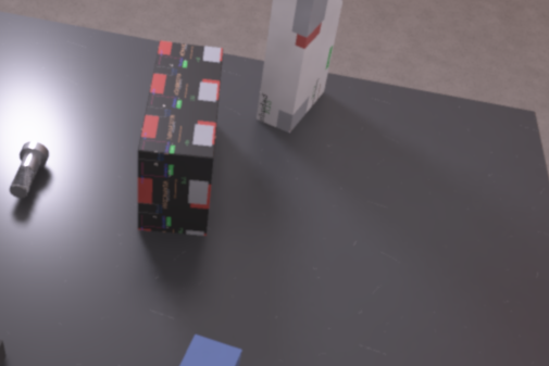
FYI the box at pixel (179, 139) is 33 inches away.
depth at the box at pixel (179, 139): 33 inches
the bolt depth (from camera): 36 inches
